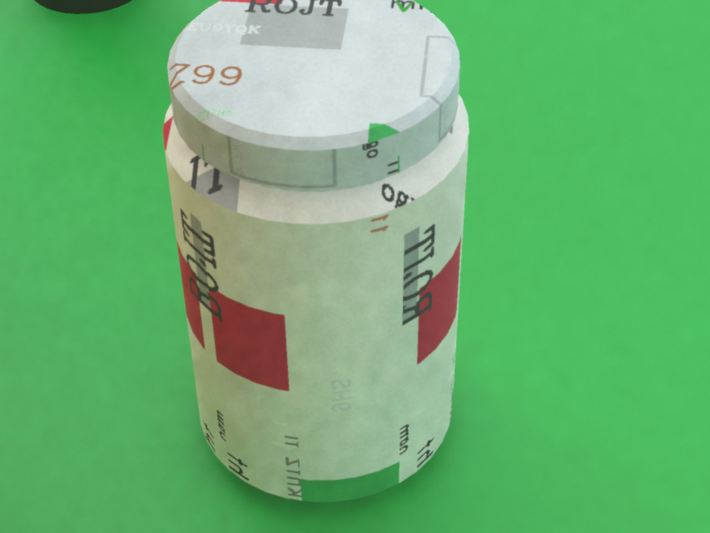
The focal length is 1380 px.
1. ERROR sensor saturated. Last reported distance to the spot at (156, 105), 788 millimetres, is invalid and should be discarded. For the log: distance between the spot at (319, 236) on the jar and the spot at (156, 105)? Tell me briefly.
About 219 millimetres, straight-line.
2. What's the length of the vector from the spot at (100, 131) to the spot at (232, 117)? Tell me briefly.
About 211 millimetres.
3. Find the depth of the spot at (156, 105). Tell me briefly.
503 millimetres, roughly.
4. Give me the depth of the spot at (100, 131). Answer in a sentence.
It's about 492 millimetres away.
